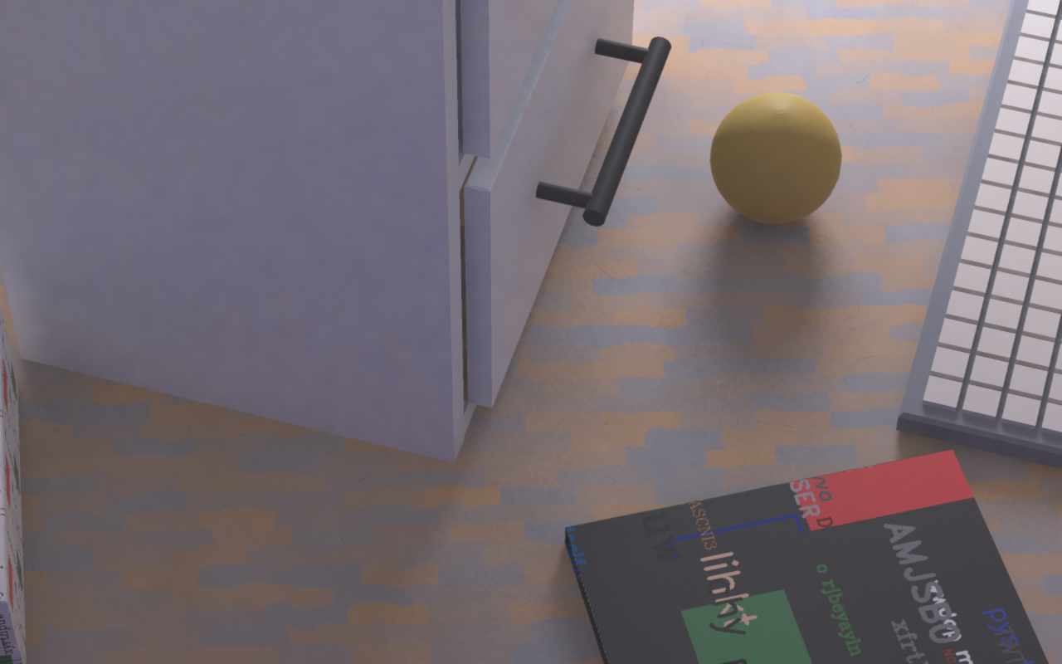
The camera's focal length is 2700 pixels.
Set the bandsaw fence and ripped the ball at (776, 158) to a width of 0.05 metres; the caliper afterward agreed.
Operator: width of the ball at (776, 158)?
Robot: 0.05 metres
